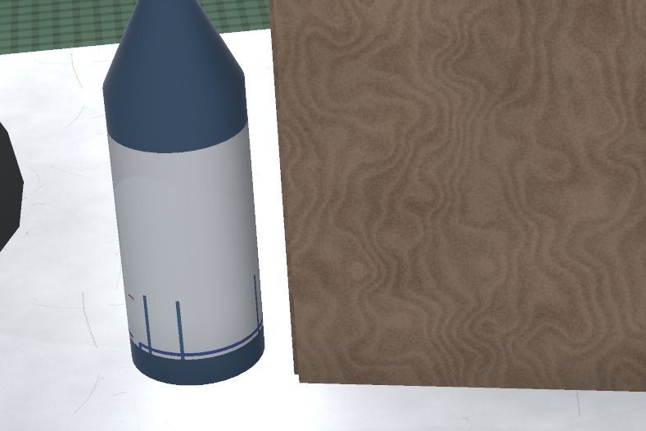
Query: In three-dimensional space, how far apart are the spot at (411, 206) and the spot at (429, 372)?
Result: 91 millimetres
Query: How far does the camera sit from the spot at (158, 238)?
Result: 996 millimetres
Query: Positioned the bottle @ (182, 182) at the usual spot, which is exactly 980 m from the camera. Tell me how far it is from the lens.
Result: That 980 m doesn't fit this picture. I'd estimate 981 millimetres.
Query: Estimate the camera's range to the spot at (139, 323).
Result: 1030 millimetres
